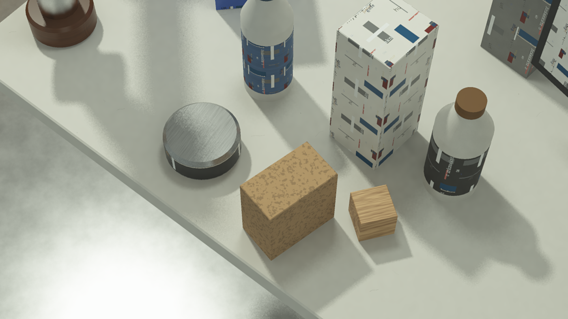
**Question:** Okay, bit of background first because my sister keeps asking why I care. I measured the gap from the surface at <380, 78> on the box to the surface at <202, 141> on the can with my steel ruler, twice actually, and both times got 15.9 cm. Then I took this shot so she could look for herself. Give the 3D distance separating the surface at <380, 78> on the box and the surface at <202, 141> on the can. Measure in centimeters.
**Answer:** 15.9 cm

